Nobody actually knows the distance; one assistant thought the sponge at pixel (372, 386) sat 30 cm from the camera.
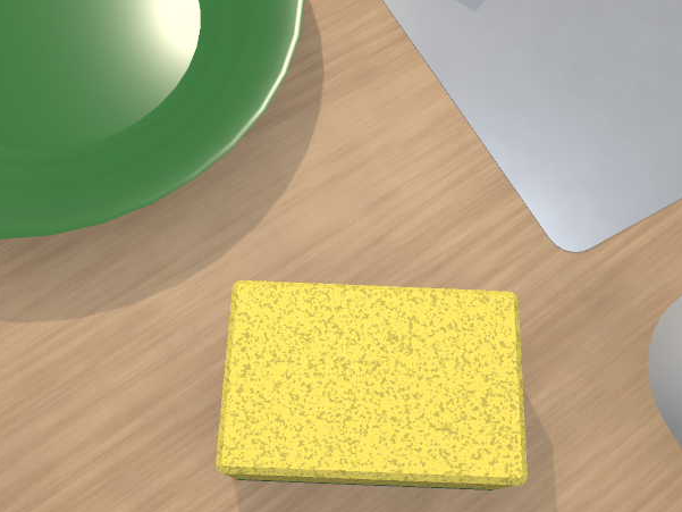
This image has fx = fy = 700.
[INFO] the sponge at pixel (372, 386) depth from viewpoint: 21.5 cm
